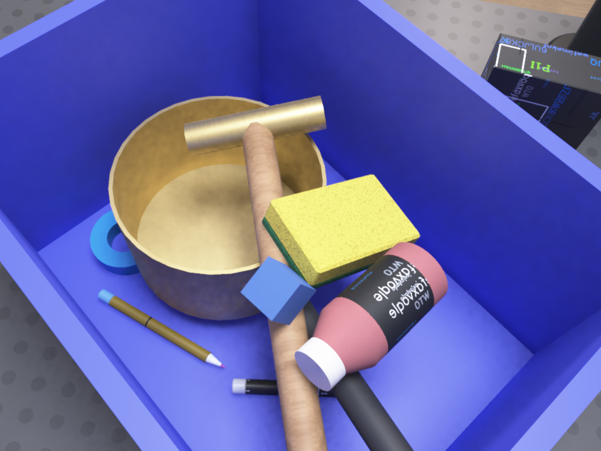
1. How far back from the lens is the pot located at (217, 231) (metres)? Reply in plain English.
Roughly 0.551m from the viewpoint.
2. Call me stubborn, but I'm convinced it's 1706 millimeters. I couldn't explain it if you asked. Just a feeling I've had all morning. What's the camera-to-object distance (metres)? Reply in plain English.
Close to 0.551m.
